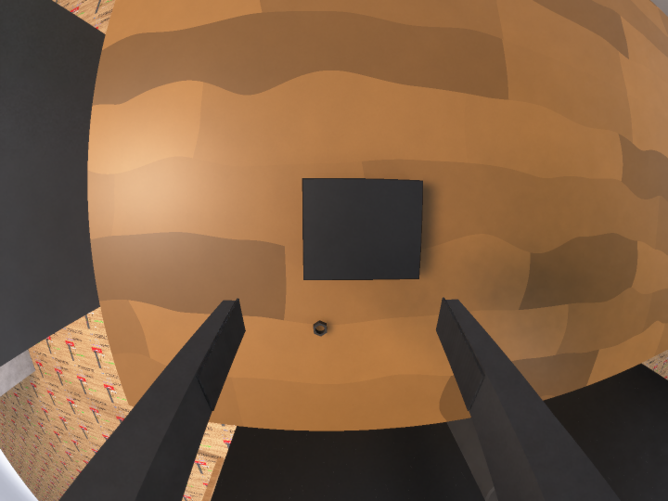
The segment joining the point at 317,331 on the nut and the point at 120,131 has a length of 9 in.
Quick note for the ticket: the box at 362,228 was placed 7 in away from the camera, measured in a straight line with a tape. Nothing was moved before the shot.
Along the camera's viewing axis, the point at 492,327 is 8 in out.
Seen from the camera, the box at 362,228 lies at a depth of 7 in.
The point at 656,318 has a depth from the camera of 9 in.
